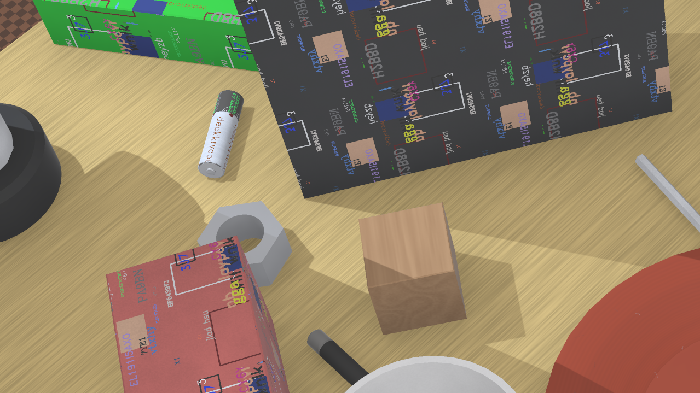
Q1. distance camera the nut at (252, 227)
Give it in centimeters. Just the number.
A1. 86.5

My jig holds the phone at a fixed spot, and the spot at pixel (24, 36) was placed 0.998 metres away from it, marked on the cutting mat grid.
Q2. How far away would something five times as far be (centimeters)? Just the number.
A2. 499

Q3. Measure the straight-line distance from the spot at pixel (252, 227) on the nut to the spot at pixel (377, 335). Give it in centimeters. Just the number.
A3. 9.3

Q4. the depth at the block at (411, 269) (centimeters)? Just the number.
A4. 79

